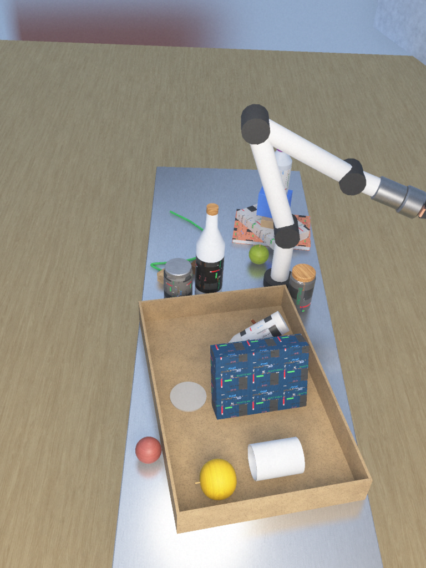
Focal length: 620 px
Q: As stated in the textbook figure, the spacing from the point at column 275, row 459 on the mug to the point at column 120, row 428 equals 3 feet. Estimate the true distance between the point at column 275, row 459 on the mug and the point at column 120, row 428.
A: 3 feet
